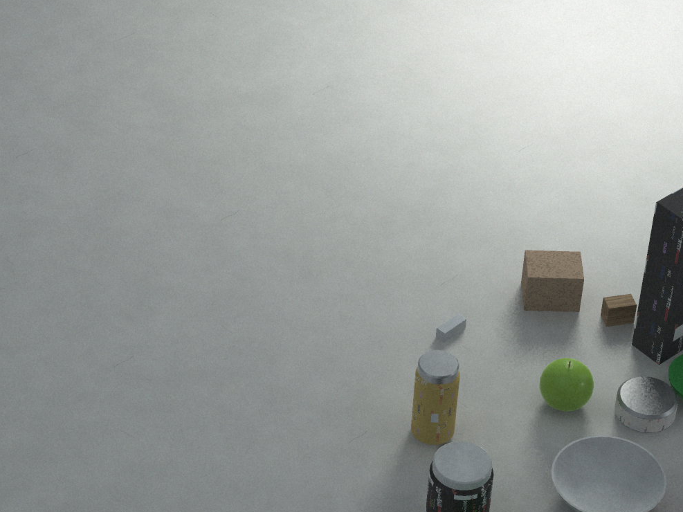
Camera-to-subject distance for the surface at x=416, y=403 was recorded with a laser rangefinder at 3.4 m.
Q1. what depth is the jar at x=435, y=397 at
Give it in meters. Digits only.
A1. 3.37

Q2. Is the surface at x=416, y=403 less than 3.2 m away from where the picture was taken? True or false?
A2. false

